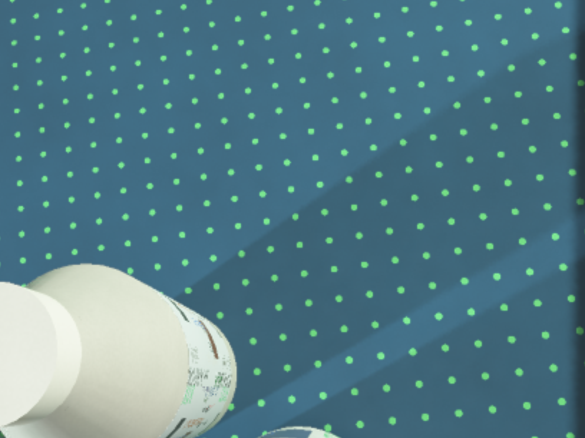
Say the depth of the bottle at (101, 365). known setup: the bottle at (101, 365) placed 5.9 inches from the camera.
5.9 inches
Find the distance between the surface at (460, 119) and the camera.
11.9 inches
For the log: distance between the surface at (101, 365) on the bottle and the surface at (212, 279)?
5.6 inches
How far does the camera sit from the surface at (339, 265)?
11.4 inches
